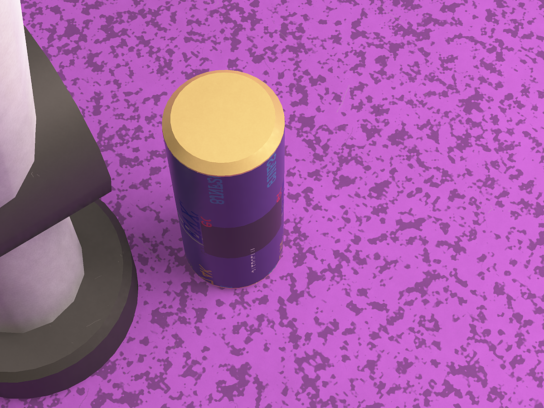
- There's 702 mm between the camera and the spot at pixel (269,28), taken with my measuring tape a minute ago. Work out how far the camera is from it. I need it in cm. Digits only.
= 70.2
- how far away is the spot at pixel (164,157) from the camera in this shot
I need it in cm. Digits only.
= 66
